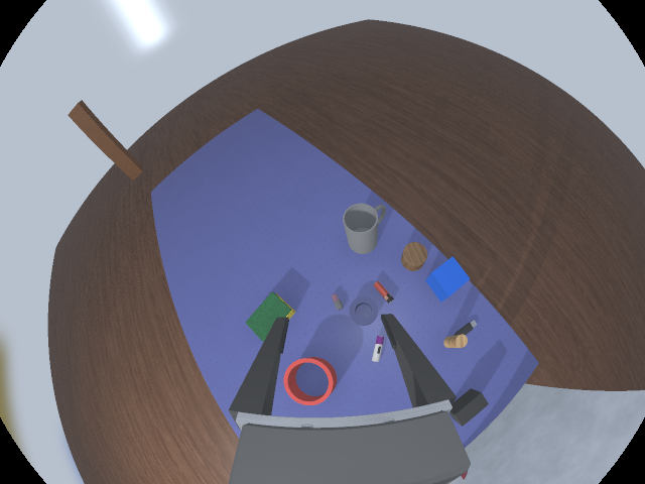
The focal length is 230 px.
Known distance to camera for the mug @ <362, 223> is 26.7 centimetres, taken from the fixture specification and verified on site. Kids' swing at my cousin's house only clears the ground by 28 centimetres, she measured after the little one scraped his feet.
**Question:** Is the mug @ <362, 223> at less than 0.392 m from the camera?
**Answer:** yes

